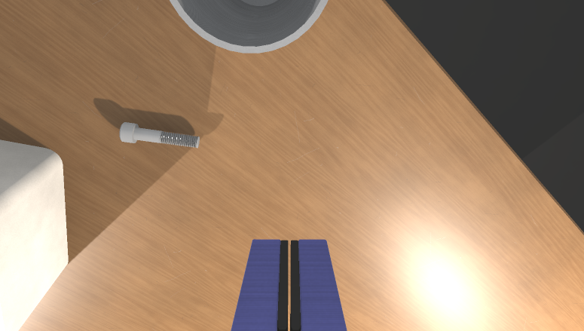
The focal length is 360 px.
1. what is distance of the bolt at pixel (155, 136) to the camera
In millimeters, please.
It's about 280 mm away.
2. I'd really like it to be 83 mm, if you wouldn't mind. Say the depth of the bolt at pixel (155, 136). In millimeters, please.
I'd estimate 280 mm.
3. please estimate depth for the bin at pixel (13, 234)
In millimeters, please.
About 251 mm.
